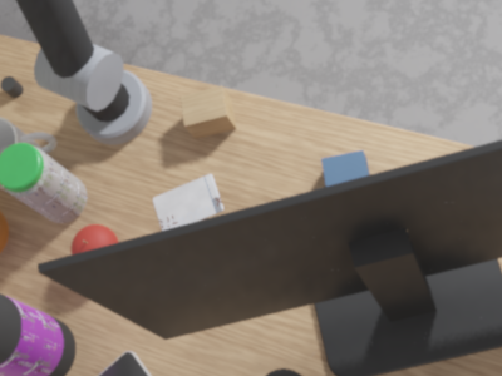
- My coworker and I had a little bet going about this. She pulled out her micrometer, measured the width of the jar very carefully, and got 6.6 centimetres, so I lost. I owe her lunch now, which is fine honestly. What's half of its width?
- 3.3 centimetres
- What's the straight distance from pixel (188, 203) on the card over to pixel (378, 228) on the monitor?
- Around 45 centimetres
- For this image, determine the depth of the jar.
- Around 130.7 centimetres
